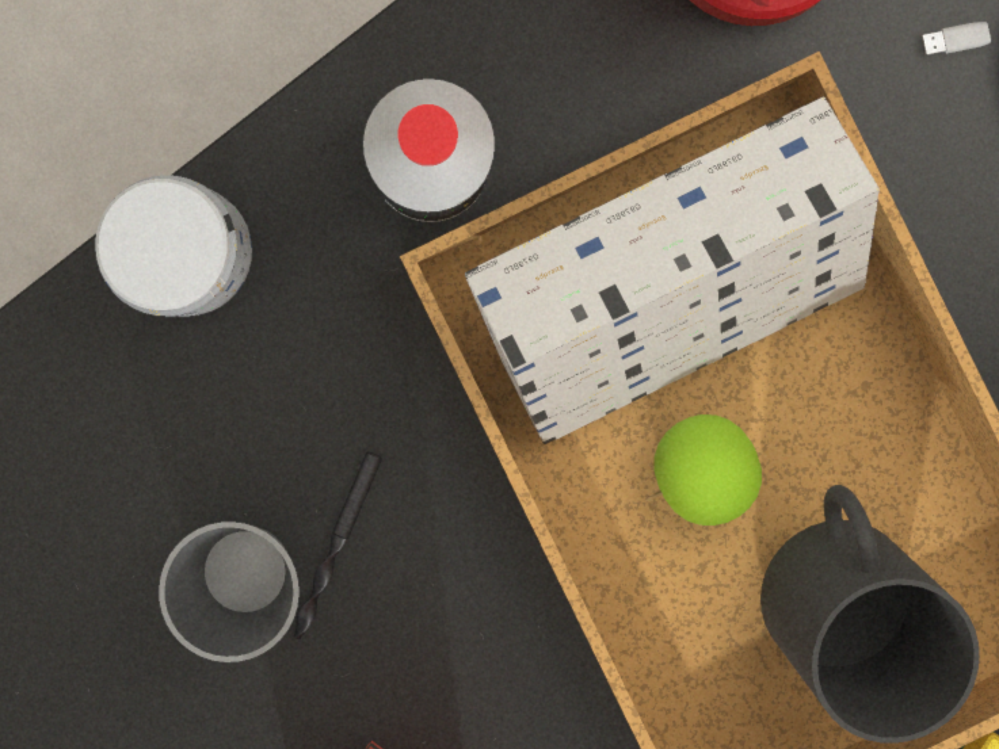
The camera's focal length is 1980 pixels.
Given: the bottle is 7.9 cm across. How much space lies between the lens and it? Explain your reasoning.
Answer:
Physical size ≈ 7.9 cm (from the question)
Edge pixels: (365, 128), (488, 170)
Apparent size = √((488 − 365)² + (170 − 128)²) = 130 px
Distance = focal length × physical size ÷ apparent size = 1980 × 7.9 ÷ 130 = 120.3 cm
